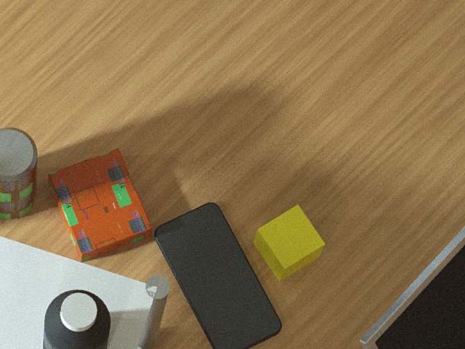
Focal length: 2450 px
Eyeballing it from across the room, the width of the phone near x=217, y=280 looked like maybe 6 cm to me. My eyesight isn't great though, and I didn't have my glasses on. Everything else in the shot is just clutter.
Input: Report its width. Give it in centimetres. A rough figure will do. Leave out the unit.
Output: 7
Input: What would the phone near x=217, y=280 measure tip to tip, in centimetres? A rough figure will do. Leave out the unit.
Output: 15
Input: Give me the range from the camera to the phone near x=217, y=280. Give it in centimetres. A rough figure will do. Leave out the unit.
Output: 239
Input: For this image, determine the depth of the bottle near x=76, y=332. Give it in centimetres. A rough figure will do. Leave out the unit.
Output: 206
